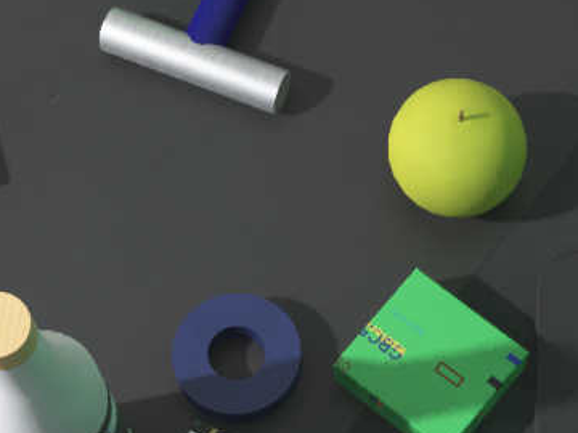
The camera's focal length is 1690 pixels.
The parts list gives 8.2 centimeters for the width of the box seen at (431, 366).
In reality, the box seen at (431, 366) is 8.2 centimeters wide.
